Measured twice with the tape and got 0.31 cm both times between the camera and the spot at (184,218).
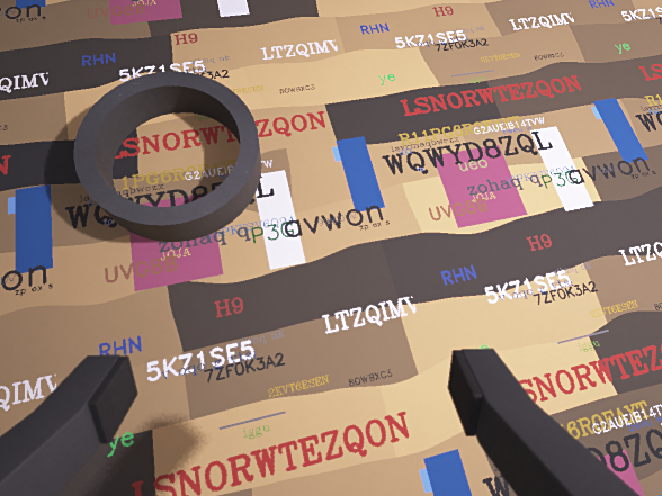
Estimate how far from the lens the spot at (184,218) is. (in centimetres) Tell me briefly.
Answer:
That 0.31 cm doesn't fit this picture. I'd estimate 21.1 cm.
